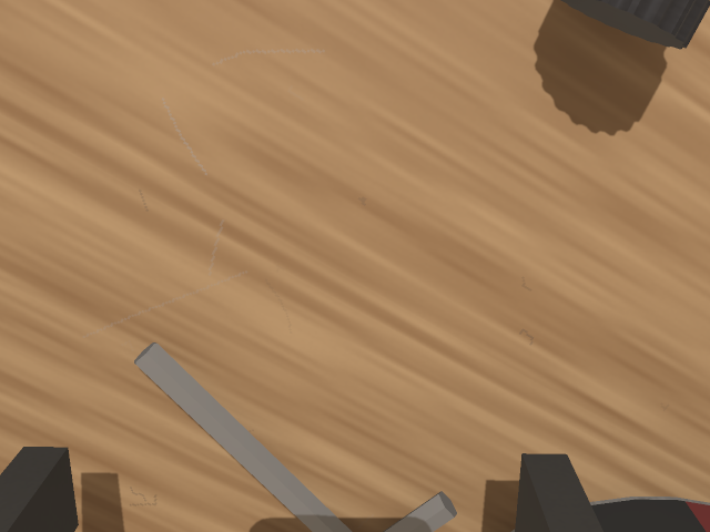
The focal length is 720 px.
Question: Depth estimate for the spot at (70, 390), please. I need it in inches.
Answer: 4.9

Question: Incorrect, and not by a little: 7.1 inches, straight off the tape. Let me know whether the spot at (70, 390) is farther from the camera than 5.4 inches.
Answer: yes

